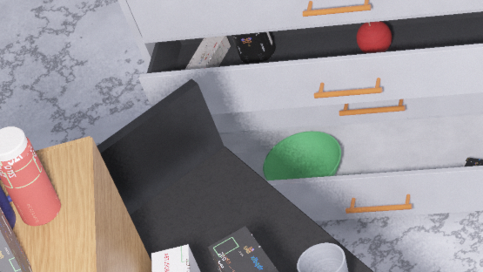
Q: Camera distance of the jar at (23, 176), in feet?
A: 10.9
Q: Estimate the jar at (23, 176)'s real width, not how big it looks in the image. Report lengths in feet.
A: 0.2
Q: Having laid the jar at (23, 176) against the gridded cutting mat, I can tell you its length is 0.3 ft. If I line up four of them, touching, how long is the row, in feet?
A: 1.2
